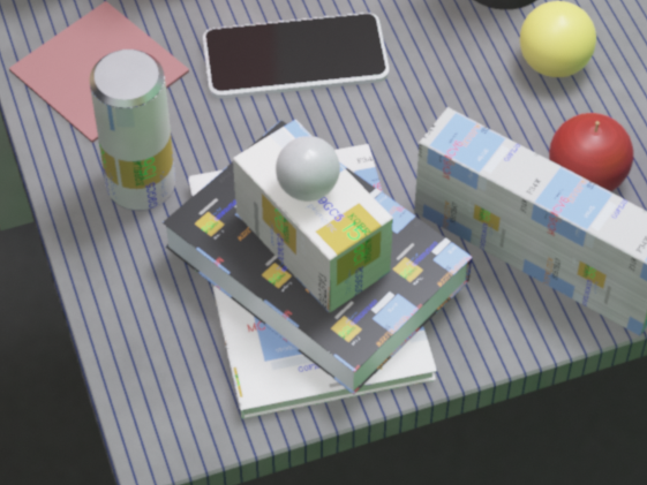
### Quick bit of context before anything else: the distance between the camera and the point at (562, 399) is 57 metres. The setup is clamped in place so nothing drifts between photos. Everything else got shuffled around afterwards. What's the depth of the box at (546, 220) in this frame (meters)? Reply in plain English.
1.3 metres from the camera.

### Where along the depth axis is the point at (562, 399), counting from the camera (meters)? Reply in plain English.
About 2.05 metres, going by the photo. Is 57 metres a typo?

